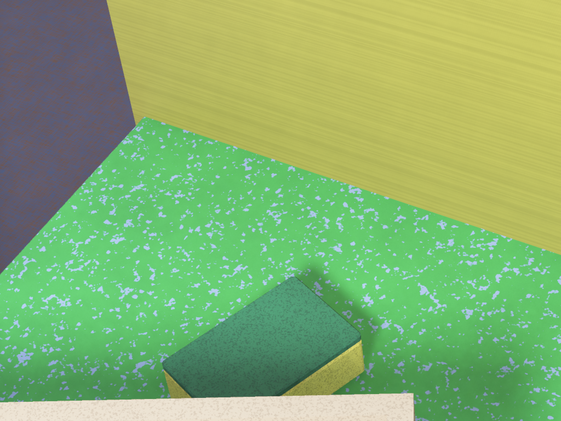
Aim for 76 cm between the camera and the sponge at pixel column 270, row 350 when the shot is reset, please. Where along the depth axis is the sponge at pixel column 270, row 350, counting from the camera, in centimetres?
100.8 cm.
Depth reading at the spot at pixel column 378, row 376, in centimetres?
103.3 cm.
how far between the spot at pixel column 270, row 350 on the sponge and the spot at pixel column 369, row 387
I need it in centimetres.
7.4 cm.
